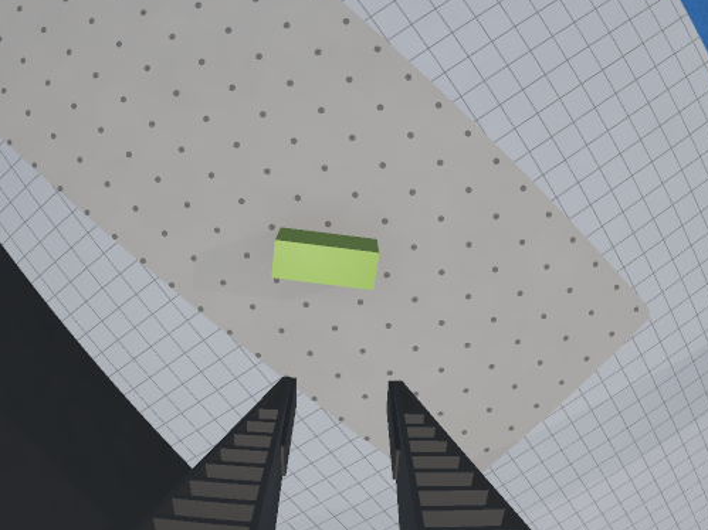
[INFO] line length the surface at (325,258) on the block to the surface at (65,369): 616 mm
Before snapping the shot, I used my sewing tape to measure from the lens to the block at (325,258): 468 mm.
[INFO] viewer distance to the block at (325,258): 468 mm
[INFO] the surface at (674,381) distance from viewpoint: 553 mm
